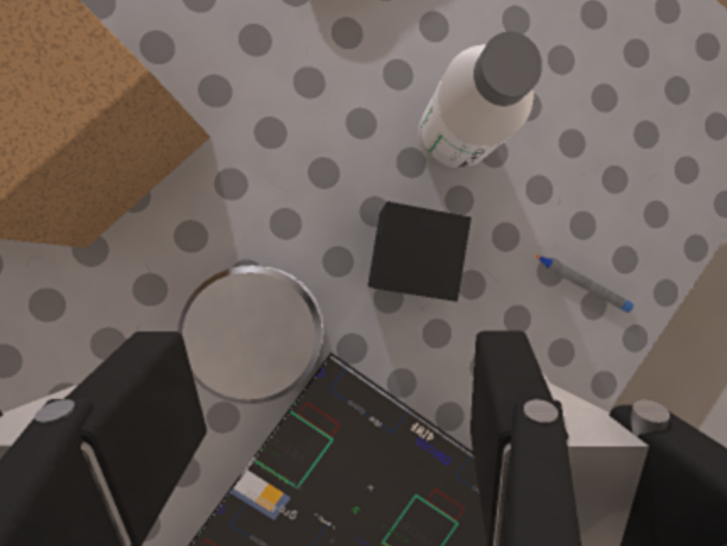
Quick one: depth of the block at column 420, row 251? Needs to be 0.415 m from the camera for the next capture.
roughly 0.27 m
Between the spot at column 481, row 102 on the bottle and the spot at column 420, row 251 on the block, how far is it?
roughly 0.088 m
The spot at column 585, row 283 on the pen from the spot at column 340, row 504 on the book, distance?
roughly 0.231 m
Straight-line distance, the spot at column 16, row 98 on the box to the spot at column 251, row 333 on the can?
roughly 0.153 m
